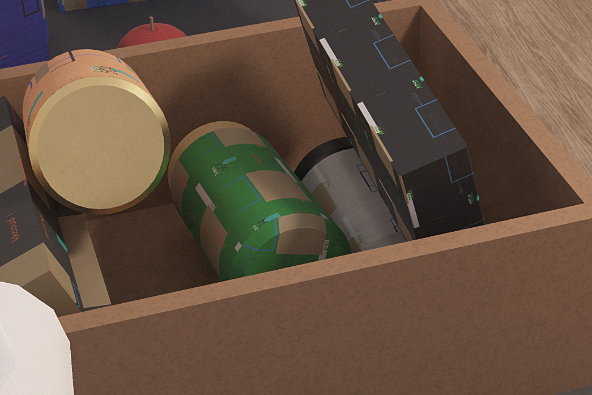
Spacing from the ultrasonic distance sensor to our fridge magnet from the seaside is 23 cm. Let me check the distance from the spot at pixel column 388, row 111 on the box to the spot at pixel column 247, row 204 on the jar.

9.9 cm

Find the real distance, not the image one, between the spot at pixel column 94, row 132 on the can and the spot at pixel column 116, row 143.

1.3 cm

